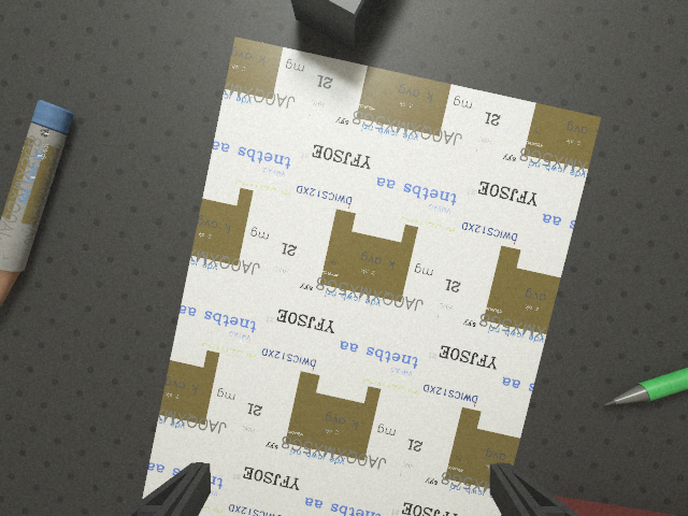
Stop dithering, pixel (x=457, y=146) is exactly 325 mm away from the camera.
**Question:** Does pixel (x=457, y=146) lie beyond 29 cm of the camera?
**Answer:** yep

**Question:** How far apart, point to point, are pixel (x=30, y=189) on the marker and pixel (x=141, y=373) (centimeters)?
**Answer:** Straight line: 16.2 cm.

